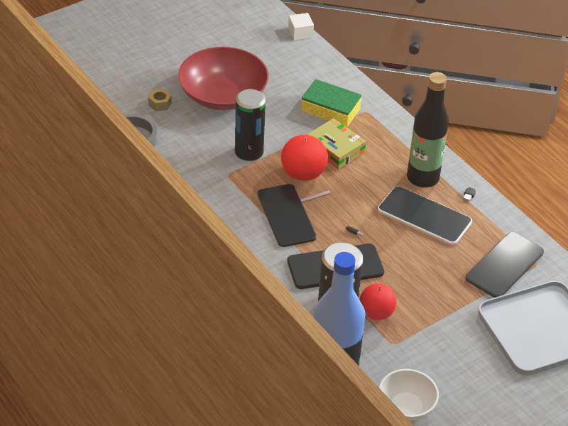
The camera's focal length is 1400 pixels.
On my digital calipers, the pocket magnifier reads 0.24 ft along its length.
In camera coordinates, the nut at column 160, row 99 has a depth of 8.7 ft.
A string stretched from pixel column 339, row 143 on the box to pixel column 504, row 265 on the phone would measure 1.3 ft.
